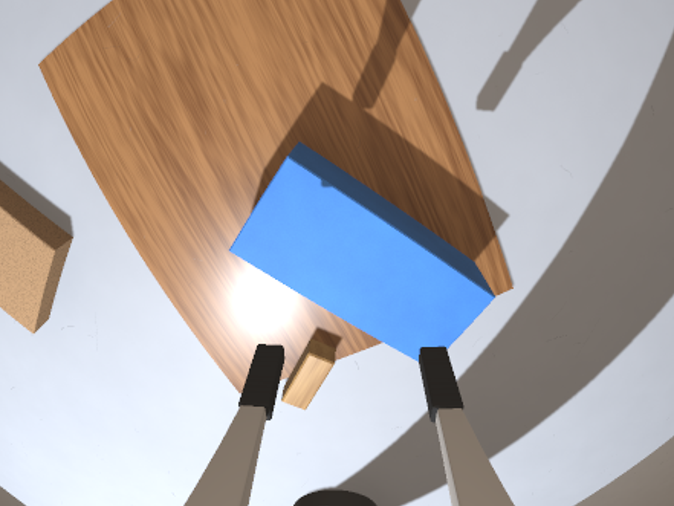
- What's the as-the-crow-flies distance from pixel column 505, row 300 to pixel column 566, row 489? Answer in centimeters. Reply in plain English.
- 29.1 centimetres
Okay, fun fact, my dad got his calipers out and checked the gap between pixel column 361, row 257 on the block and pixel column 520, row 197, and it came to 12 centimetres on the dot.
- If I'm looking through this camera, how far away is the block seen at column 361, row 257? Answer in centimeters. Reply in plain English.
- 22.2 centimetres from the camera.
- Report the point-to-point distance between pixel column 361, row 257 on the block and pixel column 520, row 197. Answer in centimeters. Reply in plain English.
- According to the information above, 12 centimetres.
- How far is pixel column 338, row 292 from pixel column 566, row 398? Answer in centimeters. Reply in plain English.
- Straight line: 25.4 centimetres.
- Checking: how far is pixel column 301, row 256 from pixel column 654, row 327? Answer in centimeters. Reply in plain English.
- Straight line: 31.8 centimetres.
